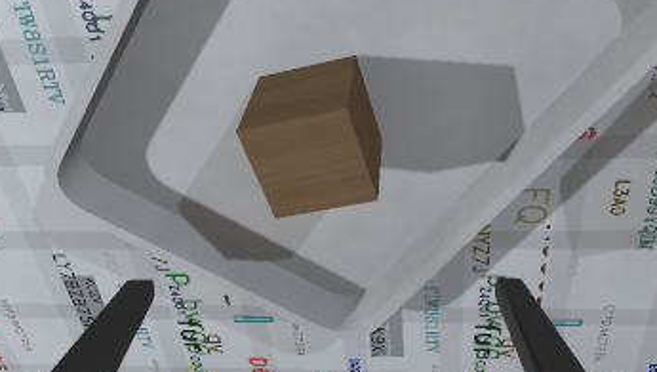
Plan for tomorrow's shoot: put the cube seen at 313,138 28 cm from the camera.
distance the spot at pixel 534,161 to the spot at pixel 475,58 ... 4.3 cm.
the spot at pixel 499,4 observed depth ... 20.9 cm.
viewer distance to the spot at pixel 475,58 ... 22.3 cm.
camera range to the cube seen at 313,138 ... 20.6 cm.
